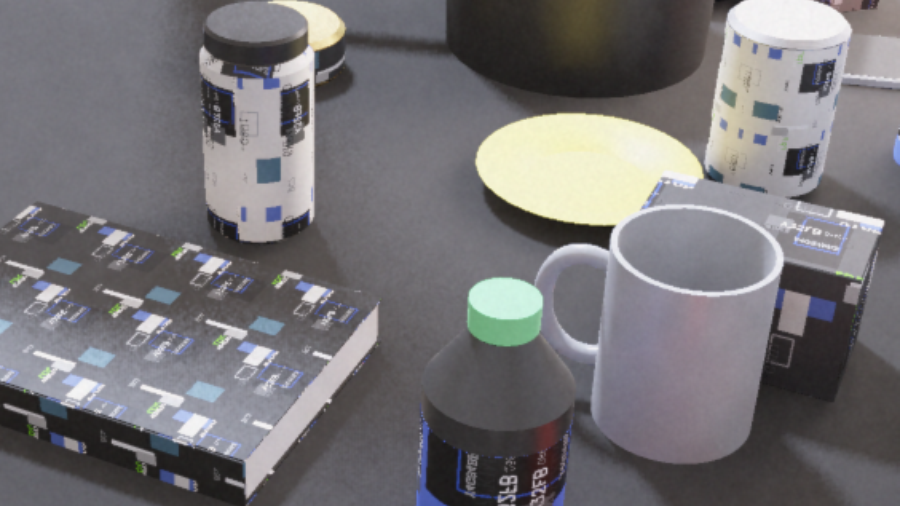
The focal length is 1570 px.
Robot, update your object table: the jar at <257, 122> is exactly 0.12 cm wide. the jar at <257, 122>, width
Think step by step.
0.12 cm can't be right, so I'll go by the picture.
Depth ≈ 89.3 cm
Endpoints: (204, 123), (312, 122)
Apparent span = √((312 - 204)² + (123 - 122)²) = 108 px
Physical span = depth × apparent span / focal length = 89.3 × 108 / 1570 = 6.1 cm
